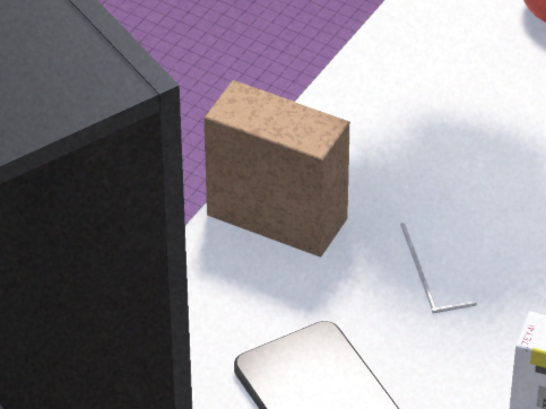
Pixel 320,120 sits 1.5 m from the camera.
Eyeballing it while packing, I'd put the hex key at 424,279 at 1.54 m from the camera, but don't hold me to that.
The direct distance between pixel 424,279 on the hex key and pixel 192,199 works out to 1.38 m.
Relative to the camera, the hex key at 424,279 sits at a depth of 1.53 m.
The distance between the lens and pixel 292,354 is 1.48 m.
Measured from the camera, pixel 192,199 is 2.9 m away.
